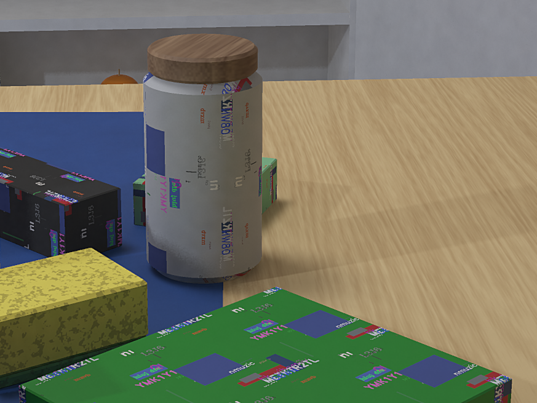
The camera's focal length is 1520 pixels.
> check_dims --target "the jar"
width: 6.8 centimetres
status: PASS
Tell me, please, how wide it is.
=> 6.8 centimetres
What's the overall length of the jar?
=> 14.6 centimetres
